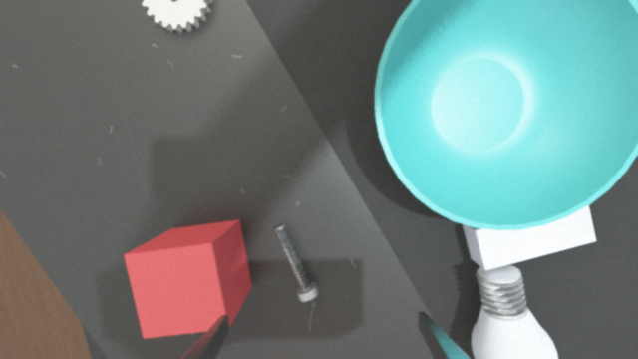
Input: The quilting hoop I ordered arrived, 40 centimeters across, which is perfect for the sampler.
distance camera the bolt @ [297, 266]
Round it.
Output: 21 centimeters
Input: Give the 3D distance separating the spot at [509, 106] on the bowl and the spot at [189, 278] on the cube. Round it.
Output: 23 centimeters
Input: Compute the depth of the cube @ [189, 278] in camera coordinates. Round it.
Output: 17 centimeters
